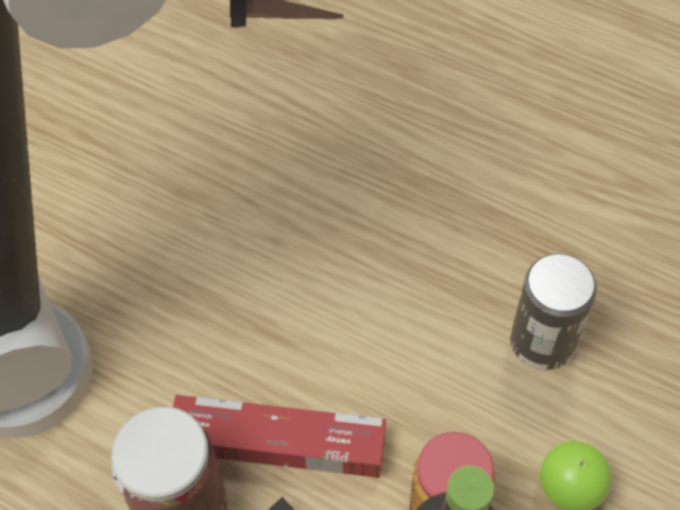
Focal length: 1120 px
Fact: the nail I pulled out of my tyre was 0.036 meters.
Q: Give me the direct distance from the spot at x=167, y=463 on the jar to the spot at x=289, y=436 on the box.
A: 0.16 meters
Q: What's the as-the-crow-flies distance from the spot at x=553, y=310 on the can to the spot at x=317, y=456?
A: 0.254 meters
